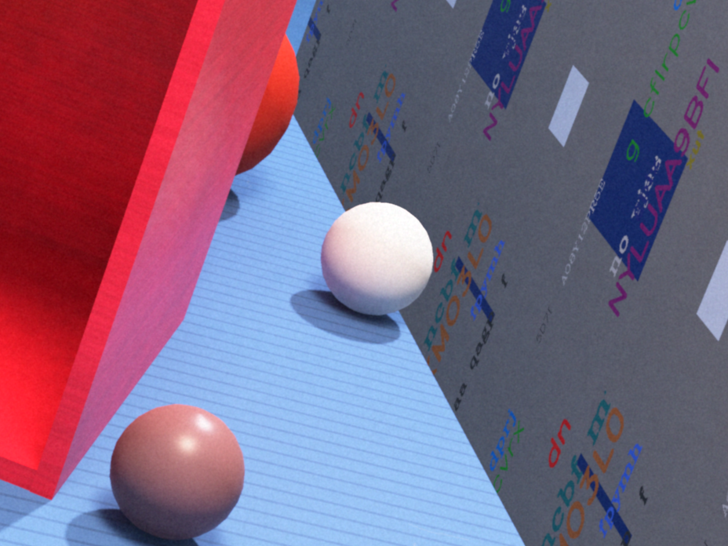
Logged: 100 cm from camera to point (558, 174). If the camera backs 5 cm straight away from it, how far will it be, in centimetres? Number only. 105
